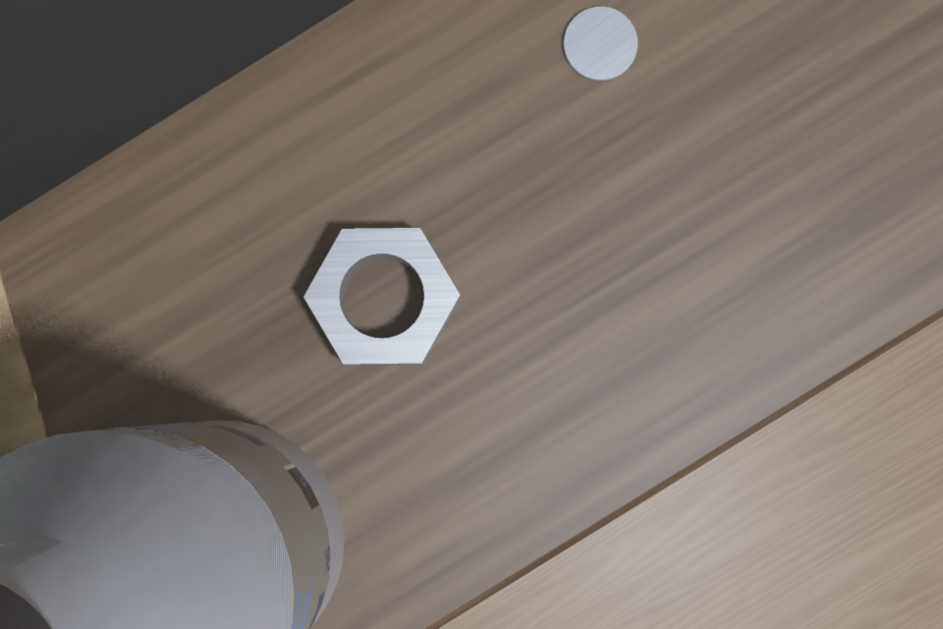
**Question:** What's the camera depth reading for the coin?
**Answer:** 41.2 centimetres

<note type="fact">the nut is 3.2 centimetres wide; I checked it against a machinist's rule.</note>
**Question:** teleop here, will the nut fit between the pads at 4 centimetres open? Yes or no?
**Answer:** Yes

